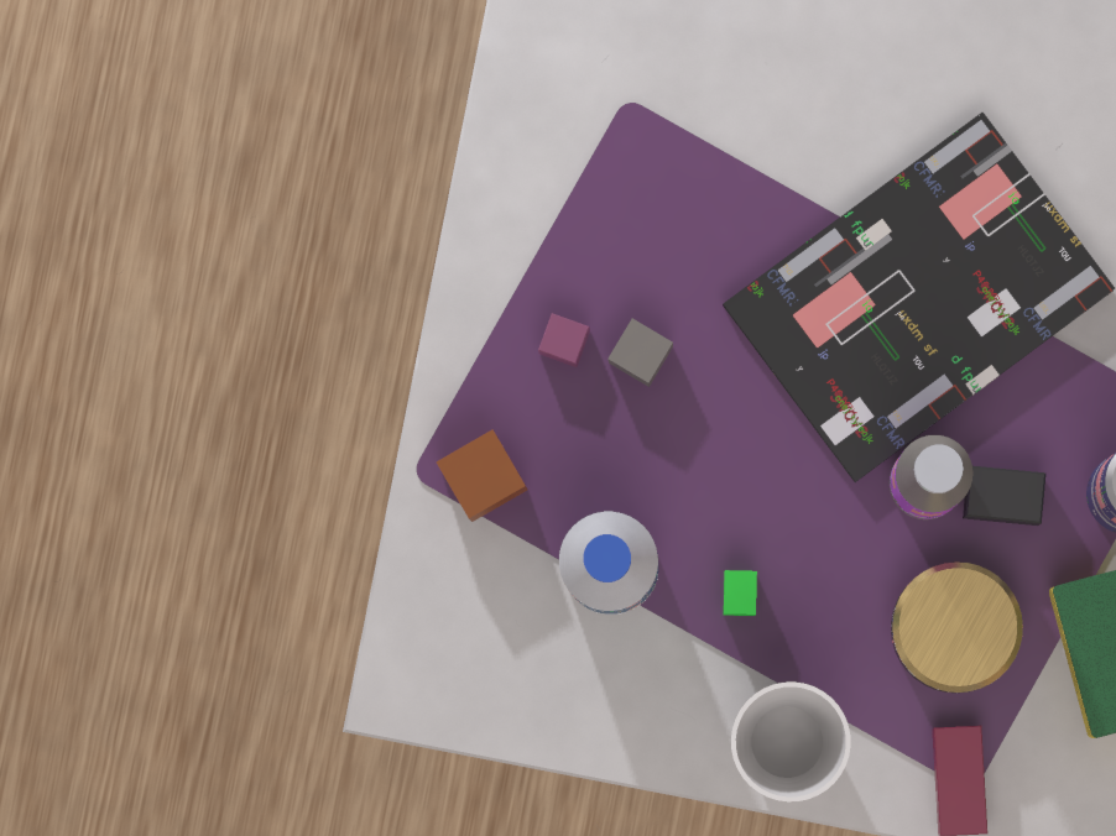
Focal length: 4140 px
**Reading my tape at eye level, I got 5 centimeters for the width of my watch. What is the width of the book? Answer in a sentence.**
Measured across, the book comes to 15 centimeters.

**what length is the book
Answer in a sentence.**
Along its longest axis, the book measures 21 centimeters.

